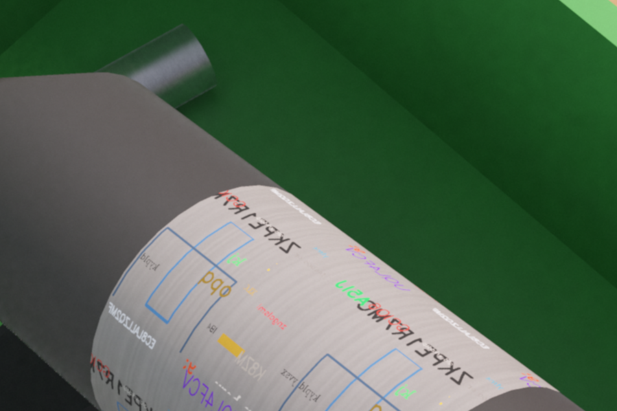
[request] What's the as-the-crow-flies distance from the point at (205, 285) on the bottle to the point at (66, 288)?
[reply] around 5.1cm
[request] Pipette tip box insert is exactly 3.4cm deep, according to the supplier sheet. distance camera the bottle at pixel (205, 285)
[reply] around 63.6cm
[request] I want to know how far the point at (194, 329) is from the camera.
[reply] around 63.1cm
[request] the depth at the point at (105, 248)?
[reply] around 65.8cm
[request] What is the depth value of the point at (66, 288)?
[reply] around 66.5cm
